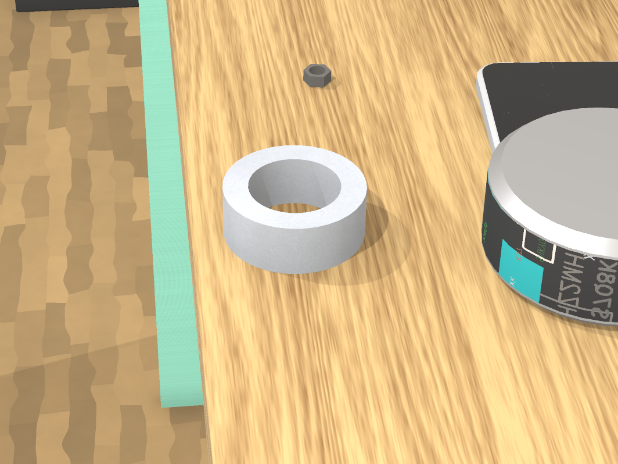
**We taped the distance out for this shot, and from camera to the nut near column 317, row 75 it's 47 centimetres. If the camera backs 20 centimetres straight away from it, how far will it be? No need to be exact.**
67 centimetres

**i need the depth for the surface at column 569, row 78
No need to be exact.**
47 centimetres

